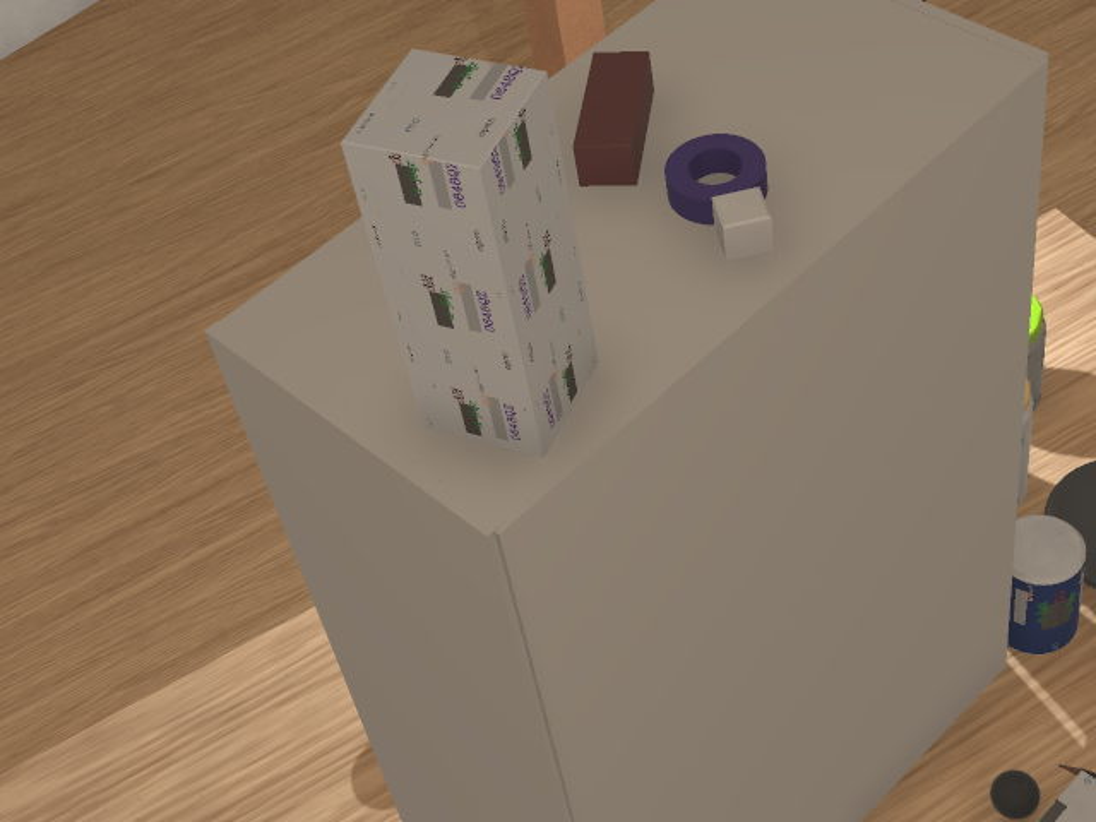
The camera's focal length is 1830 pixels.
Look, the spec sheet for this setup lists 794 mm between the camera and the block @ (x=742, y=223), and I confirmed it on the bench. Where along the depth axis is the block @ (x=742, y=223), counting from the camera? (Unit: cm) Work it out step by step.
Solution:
Distance ≈ 79.4 cm (from the question)
Answer: 79.4 cm
